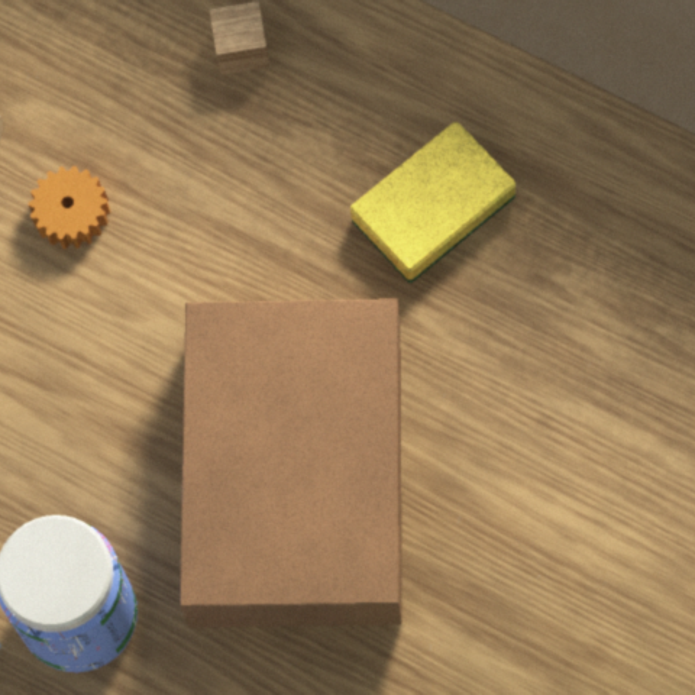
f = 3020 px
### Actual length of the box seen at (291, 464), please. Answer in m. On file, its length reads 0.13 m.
0.13 m.

